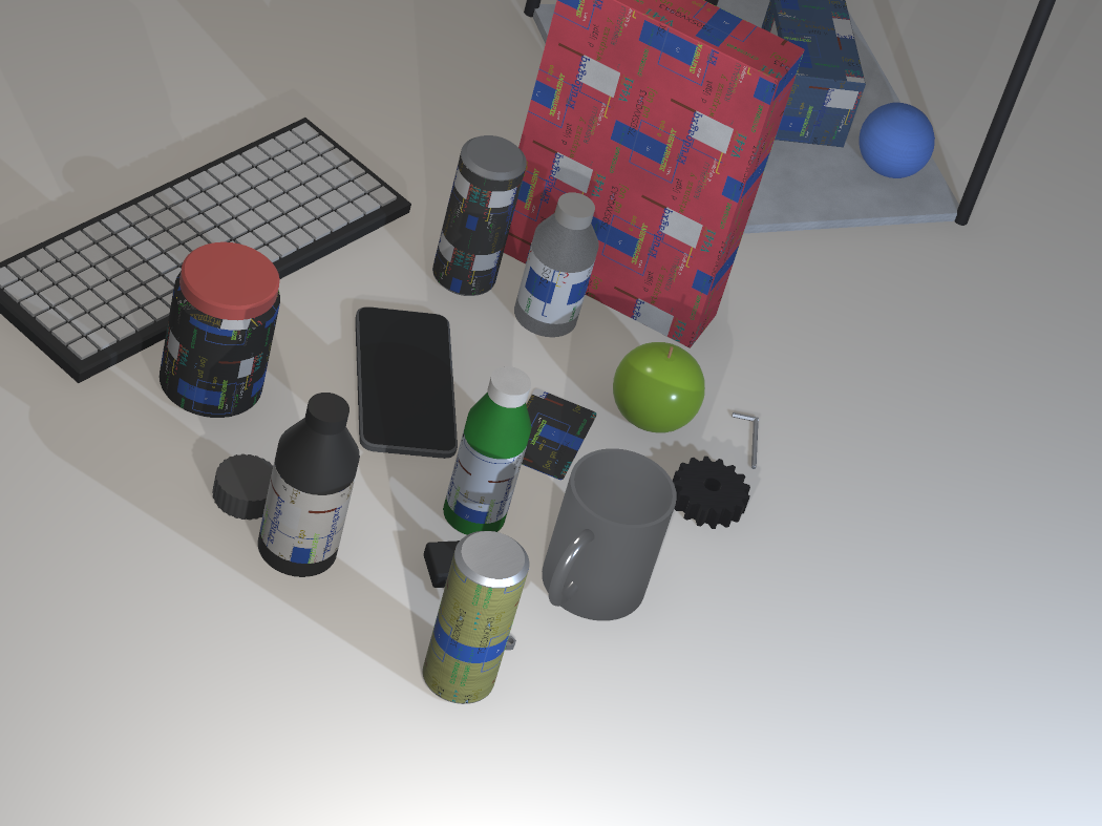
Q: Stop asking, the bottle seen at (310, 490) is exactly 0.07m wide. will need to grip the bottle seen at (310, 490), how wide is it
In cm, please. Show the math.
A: True size: about 7.0 cm (given)
There's nothing to calculate: the width is 7.0 cm.
